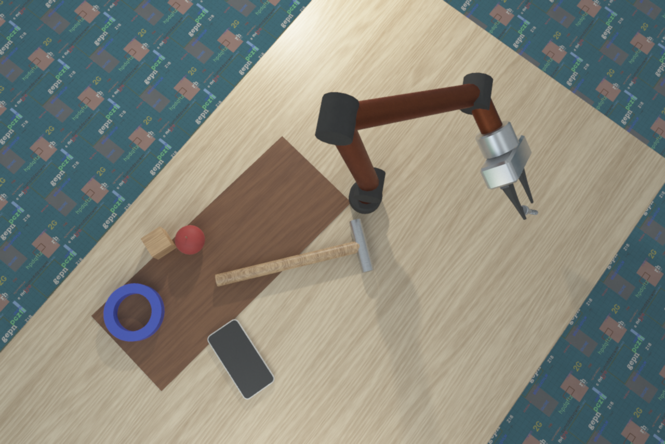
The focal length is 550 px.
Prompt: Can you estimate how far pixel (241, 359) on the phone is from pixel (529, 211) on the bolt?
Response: about 62.7 centimeters

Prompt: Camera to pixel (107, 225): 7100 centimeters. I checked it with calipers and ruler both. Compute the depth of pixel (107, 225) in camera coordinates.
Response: Roughly 182.7 centimeters. The 7100 centimeters figure must have the wrong number or unit.

